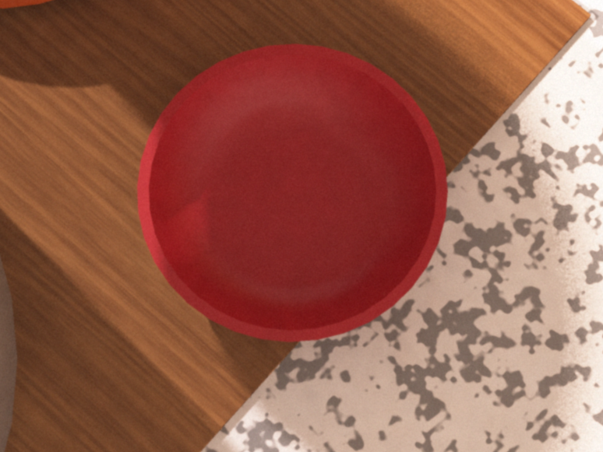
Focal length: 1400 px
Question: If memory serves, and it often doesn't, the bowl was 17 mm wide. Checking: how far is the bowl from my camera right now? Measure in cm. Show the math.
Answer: Actual size ≈ 8.0 cm
Edges: (150, 253), (433, 132)
Apparent size = √((433 − 150)² + (253 − 132)²) = 308 px
Depth = focal length × actual size ÷ apparent size = 1400 × 8.0 ÷ 308 = 36.4 cm
